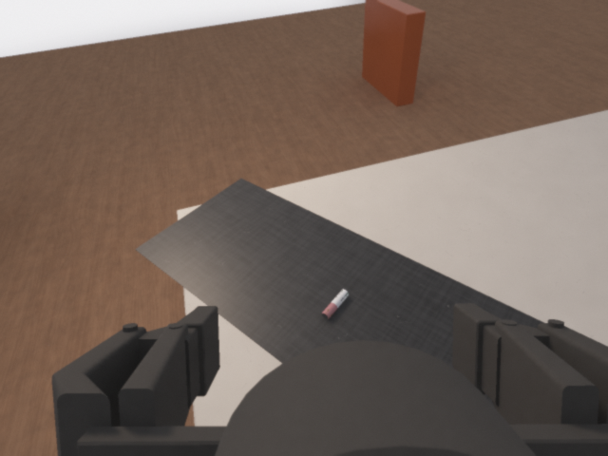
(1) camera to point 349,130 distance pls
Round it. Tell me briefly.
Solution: Estimated at 225 cm.
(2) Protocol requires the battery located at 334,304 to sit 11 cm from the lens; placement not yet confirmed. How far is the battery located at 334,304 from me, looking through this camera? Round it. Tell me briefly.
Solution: Approximately 45 cm.
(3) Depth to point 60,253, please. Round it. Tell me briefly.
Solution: Point 60,253 sits about 162 cm away.
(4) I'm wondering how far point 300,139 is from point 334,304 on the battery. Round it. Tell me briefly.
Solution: 186 cm
